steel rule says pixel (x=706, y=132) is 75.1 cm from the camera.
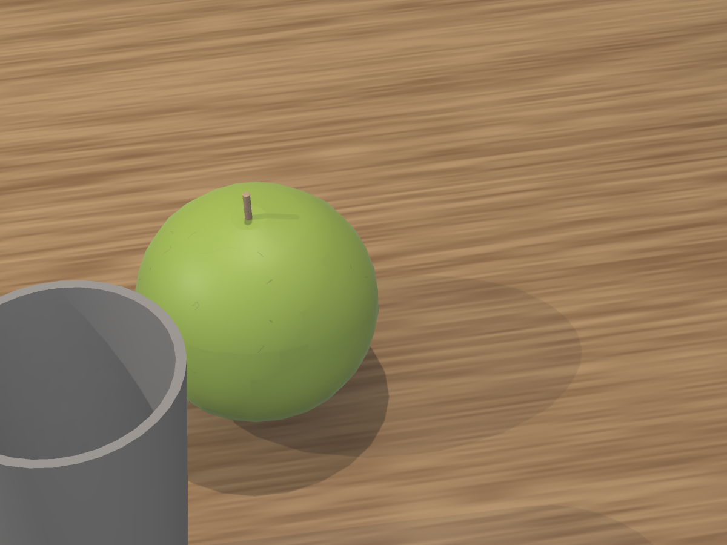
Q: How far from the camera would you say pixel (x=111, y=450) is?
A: 48.3 cm from the camera.
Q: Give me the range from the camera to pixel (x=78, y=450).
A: The camera is 56.7 cm from pixel (x=78, y=450).
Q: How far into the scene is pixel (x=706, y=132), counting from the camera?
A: You said it's 75.1 cm.
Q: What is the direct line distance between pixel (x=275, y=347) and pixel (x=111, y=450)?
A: 11.9 cm
